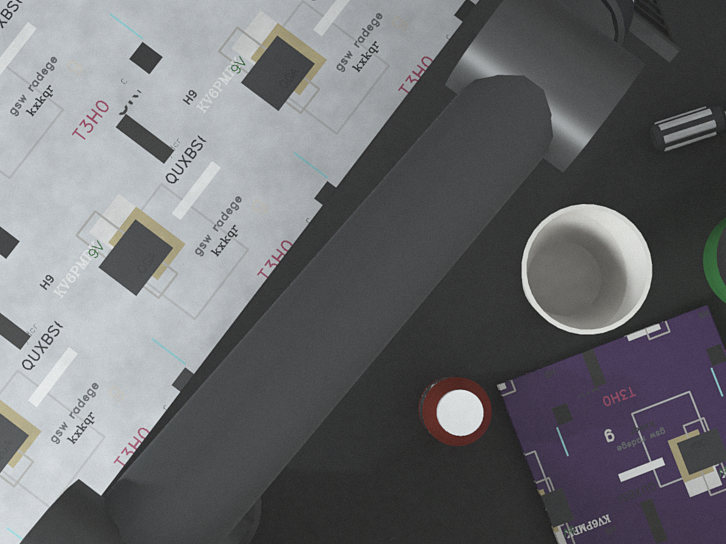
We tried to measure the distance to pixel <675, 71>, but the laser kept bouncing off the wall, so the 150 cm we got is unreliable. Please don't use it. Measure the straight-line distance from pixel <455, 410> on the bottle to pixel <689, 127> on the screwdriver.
28 cm
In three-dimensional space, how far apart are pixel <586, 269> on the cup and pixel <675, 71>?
16 cm
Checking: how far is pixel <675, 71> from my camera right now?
109 cm
